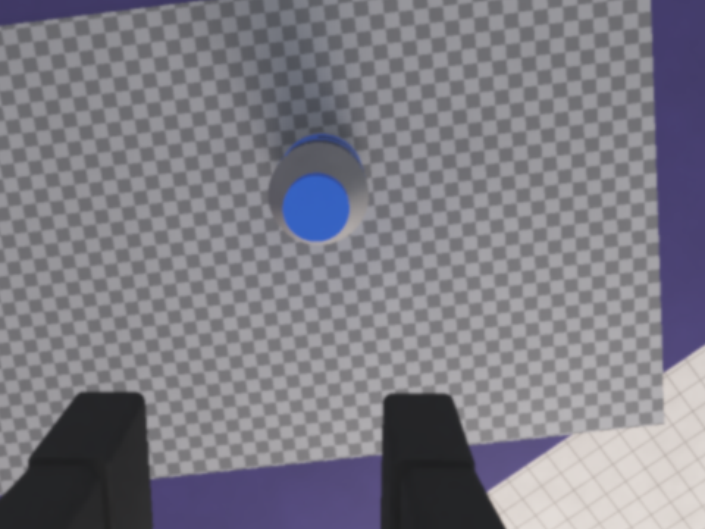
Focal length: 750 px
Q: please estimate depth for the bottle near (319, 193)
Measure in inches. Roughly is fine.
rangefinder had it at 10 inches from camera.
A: From what you told me, 10 inches.
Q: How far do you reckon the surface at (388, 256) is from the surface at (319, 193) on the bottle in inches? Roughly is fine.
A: It comes to 5 inches.
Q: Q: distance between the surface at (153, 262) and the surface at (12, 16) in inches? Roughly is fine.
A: I get 5 inches.
